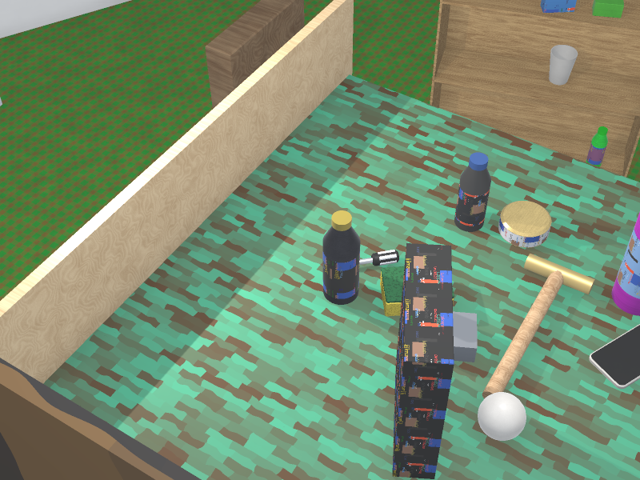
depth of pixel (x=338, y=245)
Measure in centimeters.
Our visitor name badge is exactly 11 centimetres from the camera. 135.5 centimeters
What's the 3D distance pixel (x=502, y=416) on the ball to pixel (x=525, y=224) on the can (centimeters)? 39.8 centimeters
